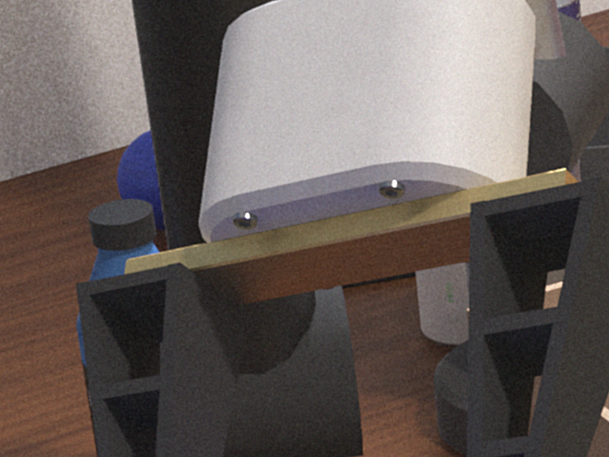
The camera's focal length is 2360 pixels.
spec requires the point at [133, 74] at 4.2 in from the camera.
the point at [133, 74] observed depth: 65.3 in
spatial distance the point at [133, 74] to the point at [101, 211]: 22.5 in
